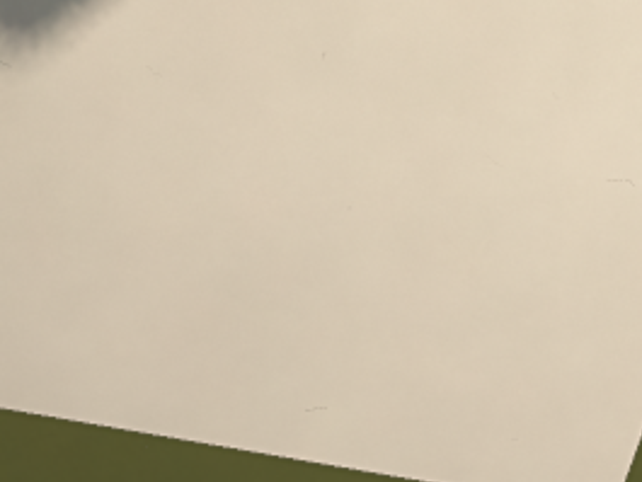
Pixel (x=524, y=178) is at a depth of 482 mm.
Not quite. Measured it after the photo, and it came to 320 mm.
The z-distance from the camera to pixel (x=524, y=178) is 320 mm.
